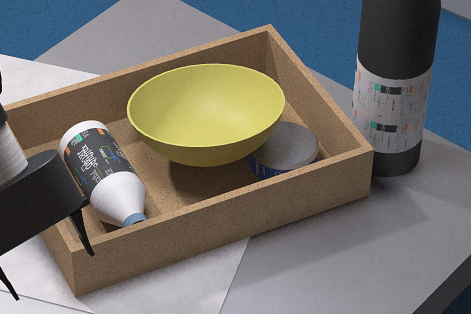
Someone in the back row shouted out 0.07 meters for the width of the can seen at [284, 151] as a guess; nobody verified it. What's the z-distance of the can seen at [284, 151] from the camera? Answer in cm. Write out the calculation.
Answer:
Physical span ≈ 8.7 cm
Opposite edges: (248, 158), (315, 136)
Apparent span = √((315 − 248)² + (158 − 136)²) = 71 px
Focal length ≈ 1480 px
Depth = focal length × physical span ÷ apparent span = 1480 × 8.7 ÷ 71 = 181.4 cm
